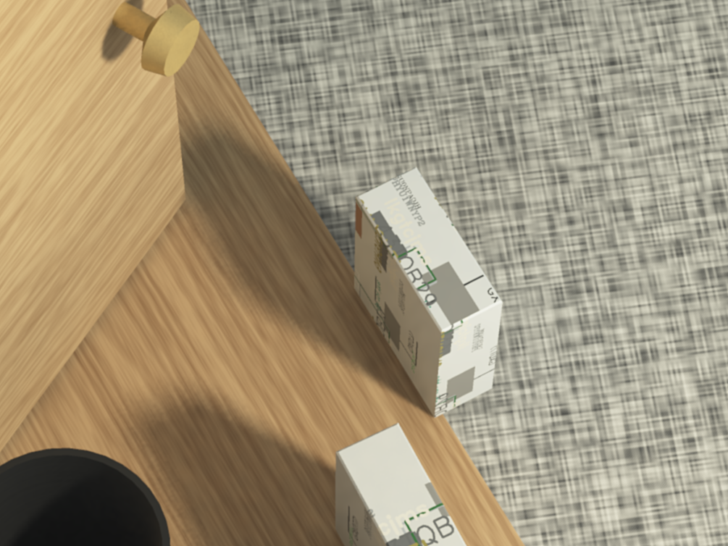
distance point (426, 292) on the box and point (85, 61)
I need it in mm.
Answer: approx. 177 millimeters
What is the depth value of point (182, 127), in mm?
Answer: approx. 1338 millimeters
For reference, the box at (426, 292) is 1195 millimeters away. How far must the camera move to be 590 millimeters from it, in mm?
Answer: 605 millimeters
